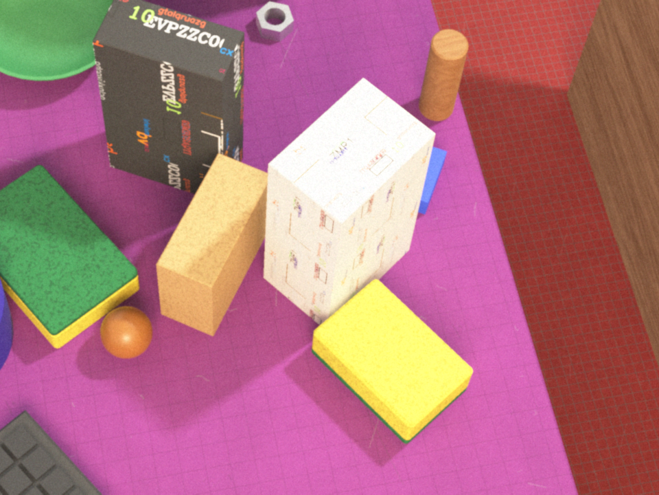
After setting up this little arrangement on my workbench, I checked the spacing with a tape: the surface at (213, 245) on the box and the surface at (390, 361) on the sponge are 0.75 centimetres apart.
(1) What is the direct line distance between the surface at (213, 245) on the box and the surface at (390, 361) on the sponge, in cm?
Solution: I think there's been a mix-up: it looks like 14.2 centimetres, not 0.75 centimetres.
